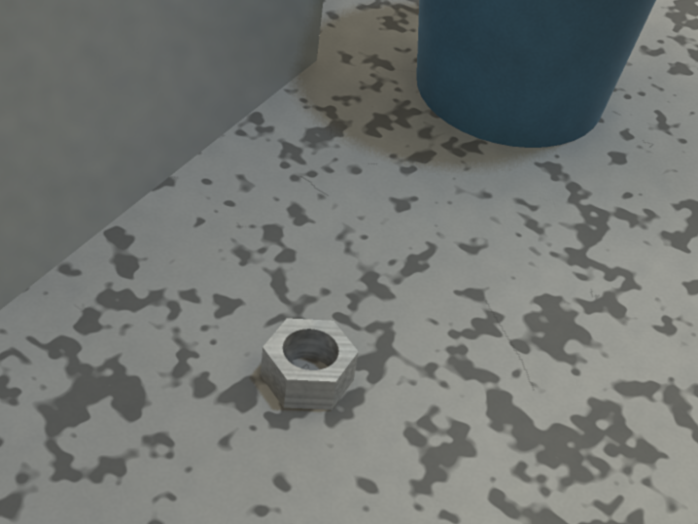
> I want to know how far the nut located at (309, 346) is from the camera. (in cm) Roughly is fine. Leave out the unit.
24
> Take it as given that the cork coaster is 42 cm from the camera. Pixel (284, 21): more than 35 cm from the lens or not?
No
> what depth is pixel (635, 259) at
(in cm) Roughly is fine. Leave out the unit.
28
